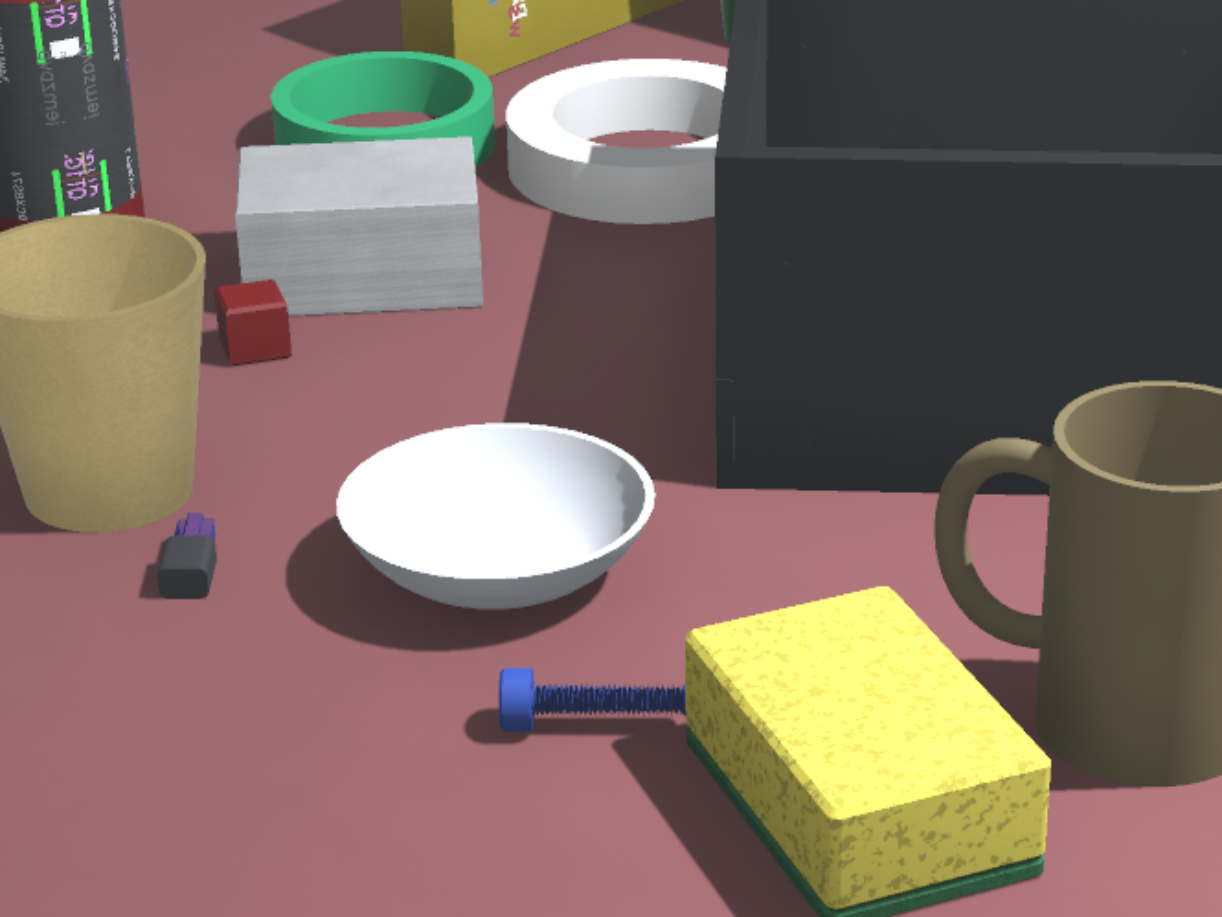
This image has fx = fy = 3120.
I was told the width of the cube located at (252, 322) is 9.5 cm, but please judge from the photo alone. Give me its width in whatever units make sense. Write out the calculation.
Depth: about 112.7 cm
Edge pixels: (219, 327), (287, 317)
Apparent size = sqrt((287 - 219)^2 + (327 - 317)^2) = 69 px
True size = depth * apparent size / focal length = 112.7 * 69 / 3120 = 2.5 cm
